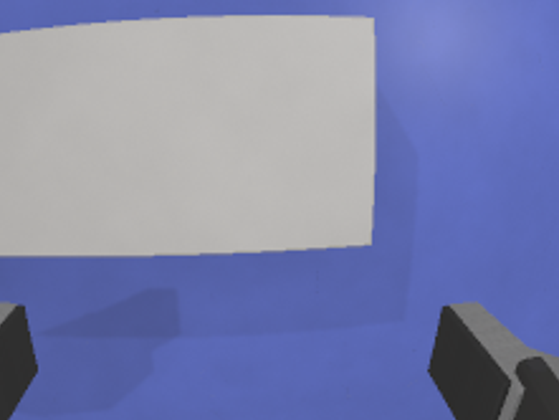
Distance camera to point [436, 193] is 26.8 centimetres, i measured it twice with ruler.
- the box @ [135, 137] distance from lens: 18.3 centimetres.
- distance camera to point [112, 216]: 19 centimetres.
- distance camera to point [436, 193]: 26.8 centimetres.
